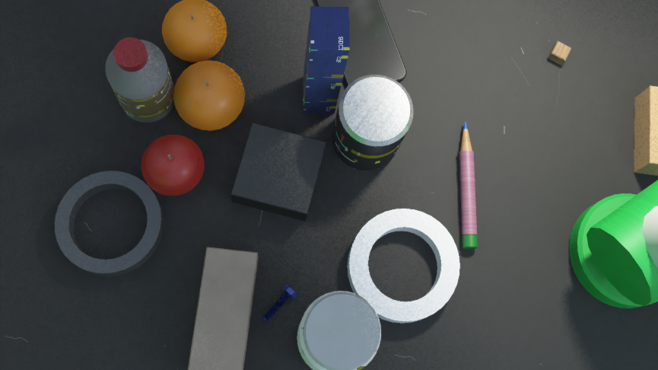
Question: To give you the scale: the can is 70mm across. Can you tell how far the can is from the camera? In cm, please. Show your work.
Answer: Actual size: about 7.0 cm (given)
Endpoints: (337, 111), (405, 134)
Size in pixels = sqrt((405 - 337)^2 + (134 - 111)^2) = 72 px
Focal length: about 900 px
Depth = focal length * actual size / size in pixels = 900 * 7.0 / 72 = 87.5 cm
